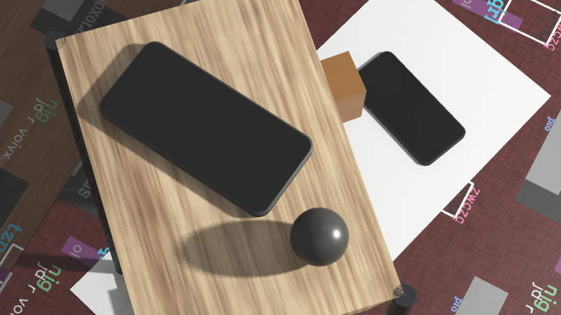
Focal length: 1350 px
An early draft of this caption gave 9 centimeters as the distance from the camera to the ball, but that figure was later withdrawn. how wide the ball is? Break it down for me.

Depth ≈ 96.3 cm
Edge pixels: (290, 236), (348, 236)
Span in pixels = 348 − 290 = 58 px
True span = depth × span in pixels / focal length = 96.3 × 58 / 1350 = 4.1 cm
